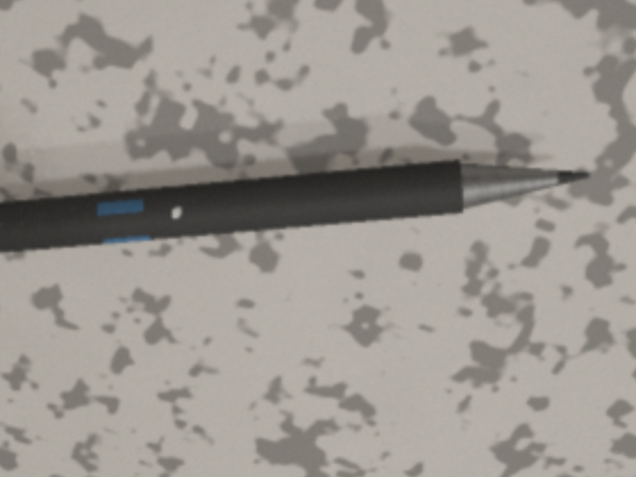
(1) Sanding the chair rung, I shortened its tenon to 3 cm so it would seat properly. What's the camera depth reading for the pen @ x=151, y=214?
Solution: Depth: 15.5 cm.
